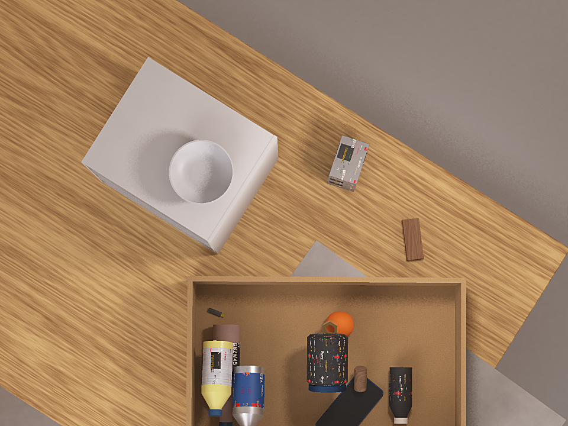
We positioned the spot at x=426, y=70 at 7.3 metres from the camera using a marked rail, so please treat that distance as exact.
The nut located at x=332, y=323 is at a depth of 6.1 metres.
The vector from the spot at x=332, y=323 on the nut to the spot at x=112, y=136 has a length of 0.9 metres.
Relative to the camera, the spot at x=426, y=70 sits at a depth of 7.3 metres.
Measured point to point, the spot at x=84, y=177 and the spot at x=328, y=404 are 1 metre apart.
